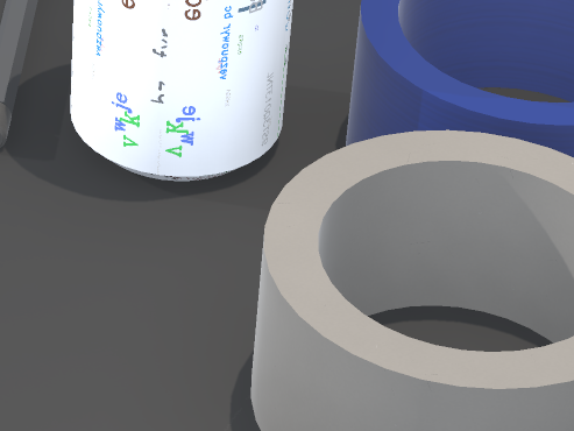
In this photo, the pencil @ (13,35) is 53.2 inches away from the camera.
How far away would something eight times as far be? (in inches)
425.6 inches.
